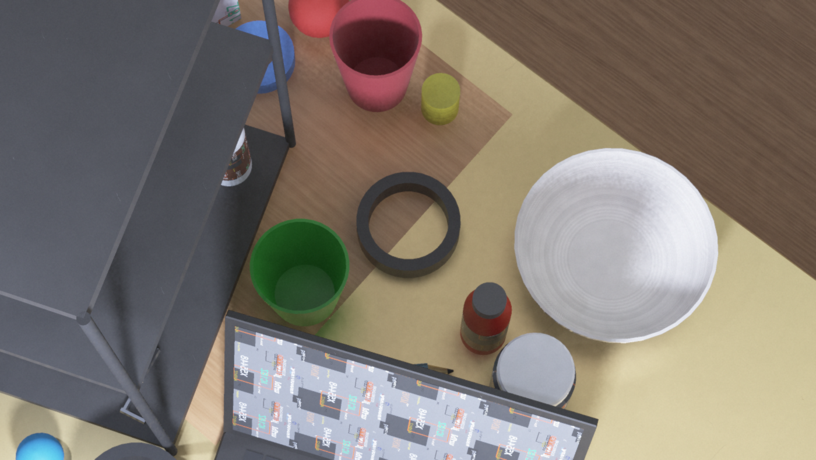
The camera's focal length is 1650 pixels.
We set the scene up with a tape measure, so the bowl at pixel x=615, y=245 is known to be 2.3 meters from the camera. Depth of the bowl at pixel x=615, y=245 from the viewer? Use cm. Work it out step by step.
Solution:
Distance = 230.0 cm, as given
No estimate is needed, so the answer is 230.0 cm.
